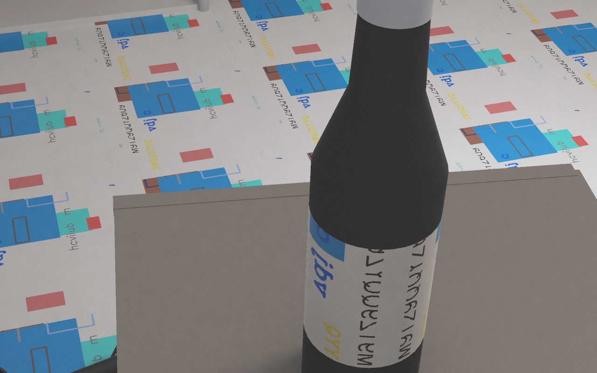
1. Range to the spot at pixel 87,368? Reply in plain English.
Its depth is about 1140 mm.
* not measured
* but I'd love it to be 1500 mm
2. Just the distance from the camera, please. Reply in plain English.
Close to 1140 mm.
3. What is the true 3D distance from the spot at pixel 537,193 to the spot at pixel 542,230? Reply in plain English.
Looks like 36 mm.
